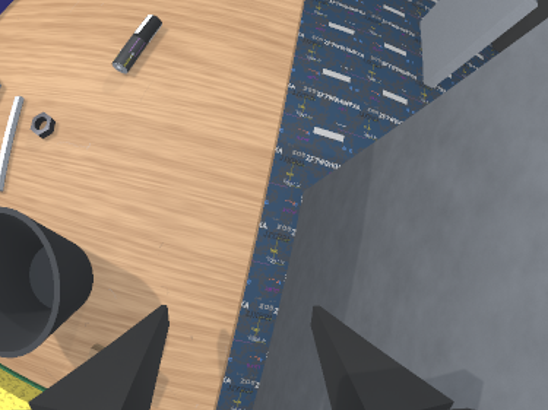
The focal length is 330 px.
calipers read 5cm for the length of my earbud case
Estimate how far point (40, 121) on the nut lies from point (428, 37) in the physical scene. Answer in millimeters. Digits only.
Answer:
1760
